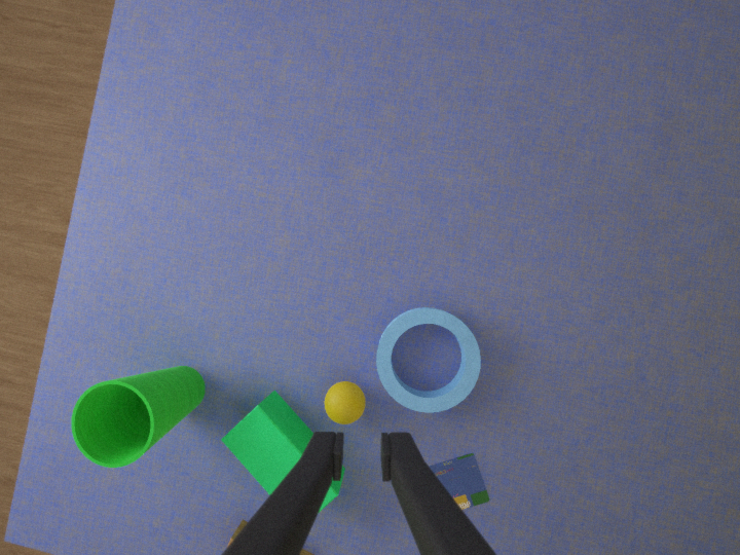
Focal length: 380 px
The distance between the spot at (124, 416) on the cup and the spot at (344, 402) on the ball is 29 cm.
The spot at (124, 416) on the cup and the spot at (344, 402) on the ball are 29 cm apart.
